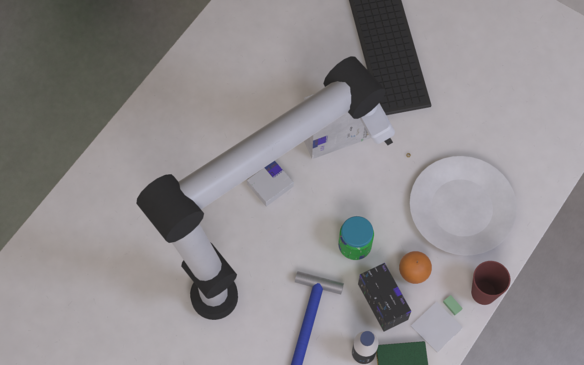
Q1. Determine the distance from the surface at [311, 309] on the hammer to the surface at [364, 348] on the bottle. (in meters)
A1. Looks like 0.18 m.

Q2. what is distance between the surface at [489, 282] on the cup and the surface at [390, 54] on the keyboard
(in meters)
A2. Somewhere around 0.63 m.

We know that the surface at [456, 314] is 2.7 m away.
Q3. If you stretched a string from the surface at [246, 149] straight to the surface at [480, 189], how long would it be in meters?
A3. 0.9 m

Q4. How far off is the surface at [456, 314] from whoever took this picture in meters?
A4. It's 2.7 m.

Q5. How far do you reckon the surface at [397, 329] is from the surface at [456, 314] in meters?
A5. I get 0.15 m.

